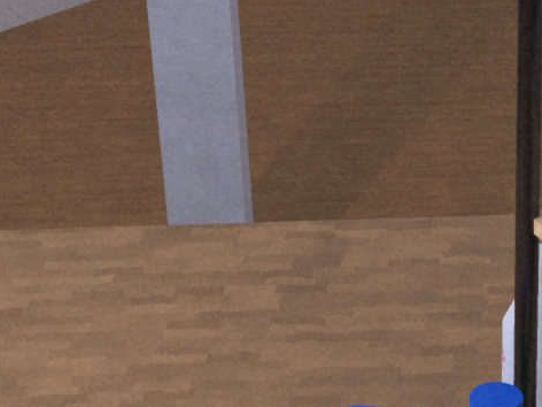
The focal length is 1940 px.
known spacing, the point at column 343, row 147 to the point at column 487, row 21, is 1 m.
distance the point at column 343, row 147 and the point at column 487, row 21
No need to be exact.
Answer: The stated value is 1 m.
